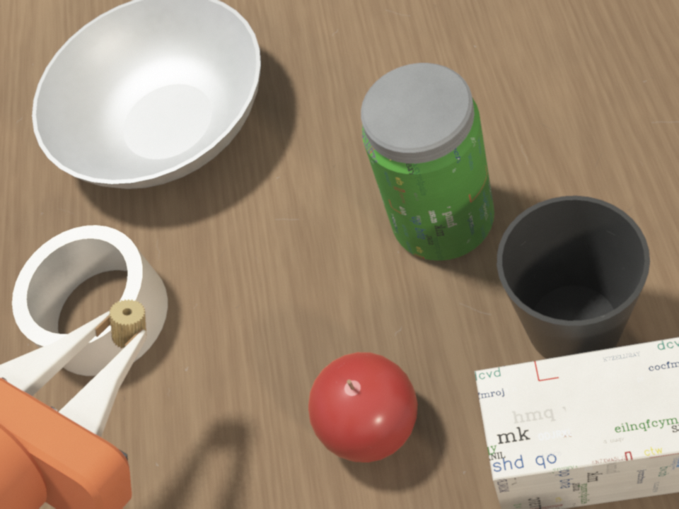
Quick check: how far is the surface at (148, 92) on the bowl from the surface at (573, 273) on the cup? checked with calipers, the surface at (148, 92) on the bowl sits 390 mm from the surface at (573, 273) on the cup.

390 mm

